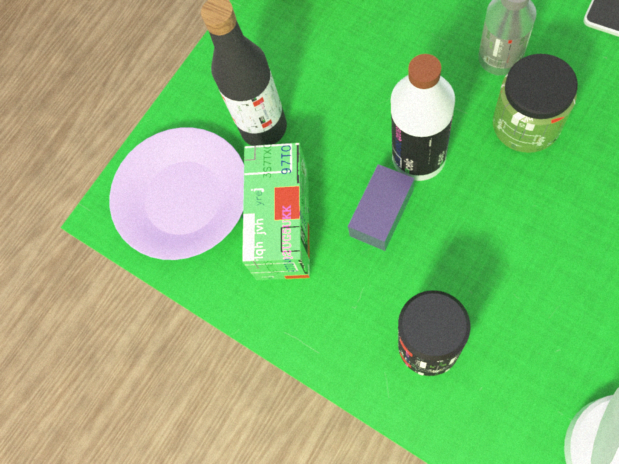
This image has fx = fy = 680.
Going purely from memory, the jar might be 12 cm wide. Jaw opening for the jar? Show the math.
Depth ≈ 73.0 cm
Opposite edges: (501, 86), (567, 118)
Apparent size = sqrt((567 - 501)^2 + (118 - 86)^2) = 73 px
Real size = depth * apparent size / focal length = 73.0 * 73 / 680 = 7.8 cm
